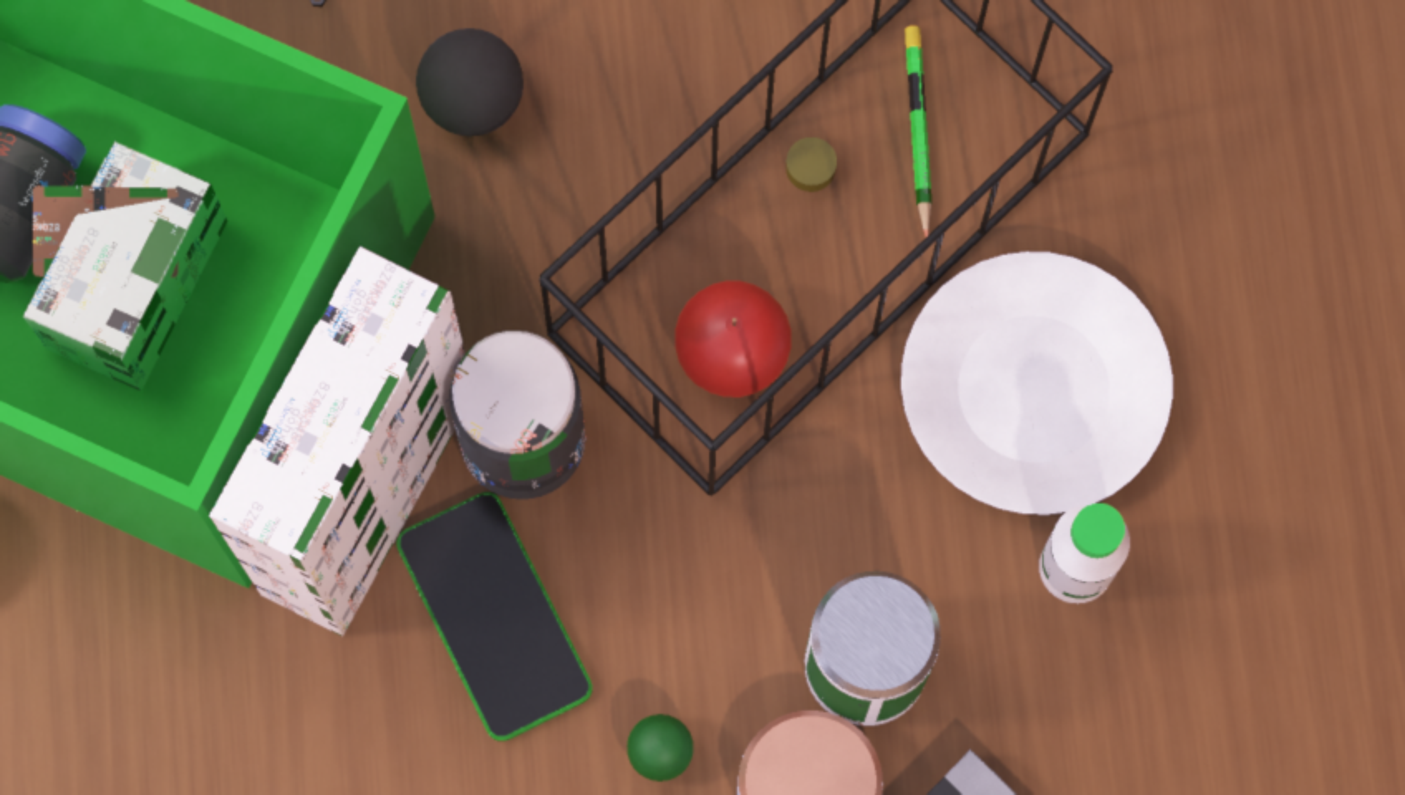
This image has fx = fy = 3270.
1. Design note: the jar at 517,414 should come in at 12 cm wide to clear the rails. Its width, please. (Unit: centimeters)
7 cm
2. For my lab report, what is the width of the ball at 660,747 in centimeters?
4 cm
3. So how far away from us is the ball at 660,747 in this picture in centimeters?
192 cm
